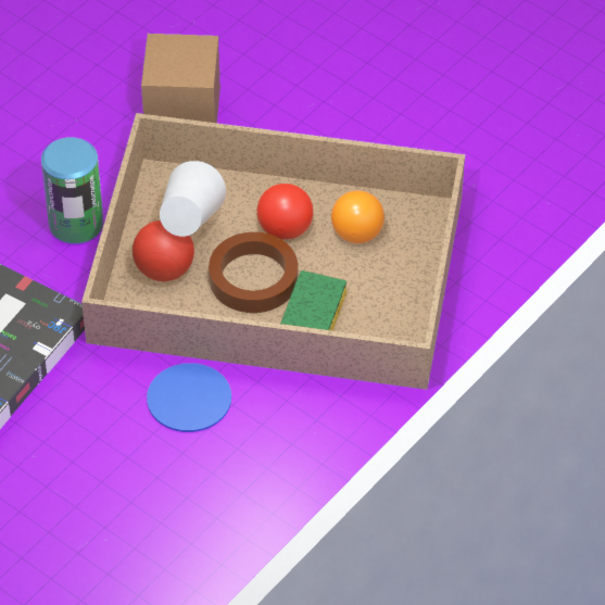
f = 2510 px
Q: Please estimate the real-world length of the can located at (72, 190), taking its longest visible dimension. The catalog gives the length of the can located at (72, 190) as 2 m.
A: Roughly 0.13 m. The 2 m figure must have the wrong number or unit.
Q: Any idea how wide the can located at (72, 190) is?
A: Looks like 0.06 m.
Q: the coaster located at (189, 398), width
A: Approximately 0.1 m.
